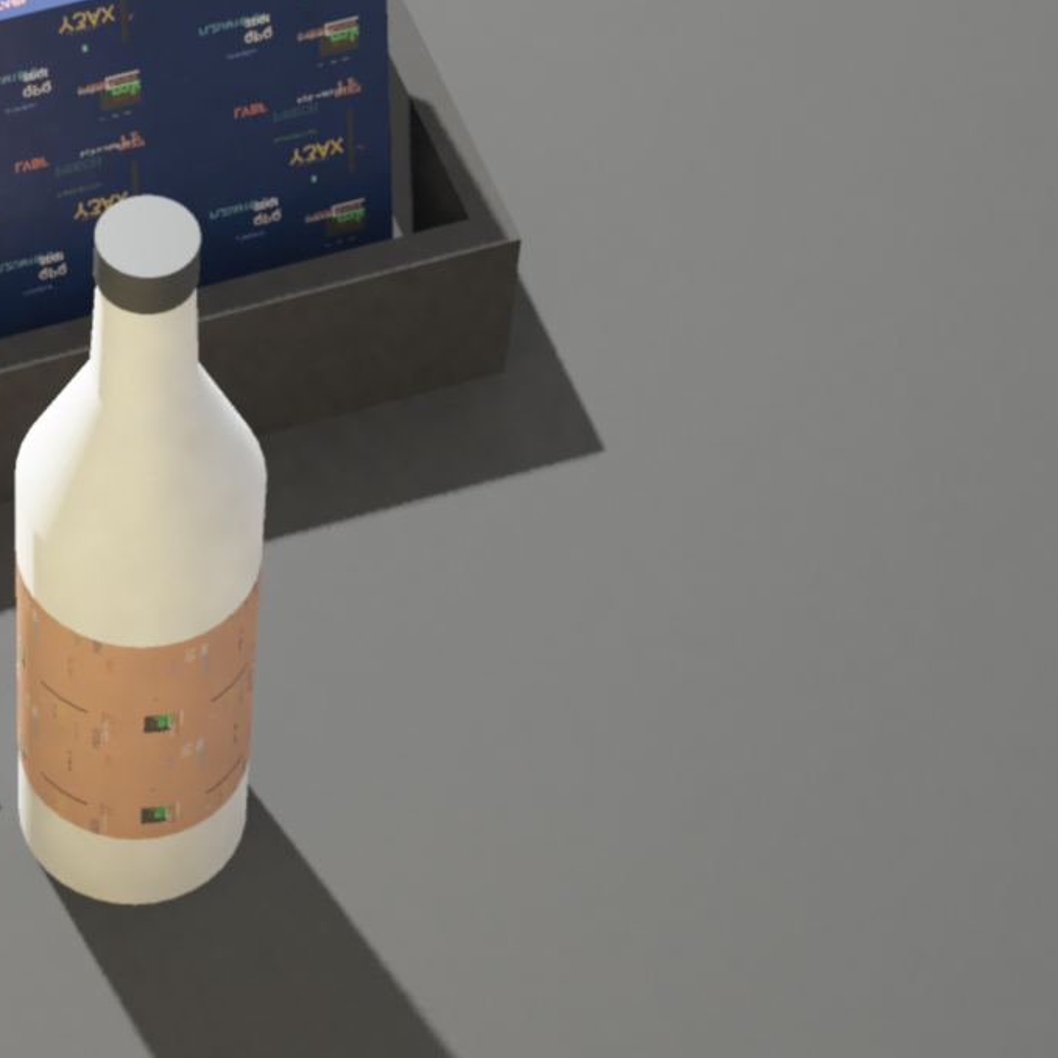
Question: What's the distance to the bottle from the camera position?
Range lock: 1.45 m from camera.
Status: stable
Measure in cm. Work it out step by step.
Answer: Depth ≈ 145.0 cm (given)
Answer: 145.0 cm
